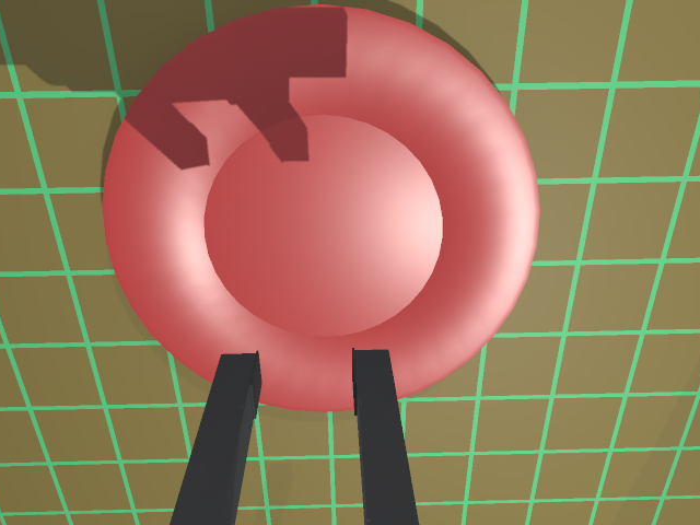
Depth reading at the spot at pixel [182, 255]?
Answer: Approximately 26.4 cm.
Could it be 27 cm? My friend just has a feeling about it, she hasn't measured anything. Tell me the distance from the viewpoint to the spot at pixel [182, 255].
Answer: That's 26.4 cm.
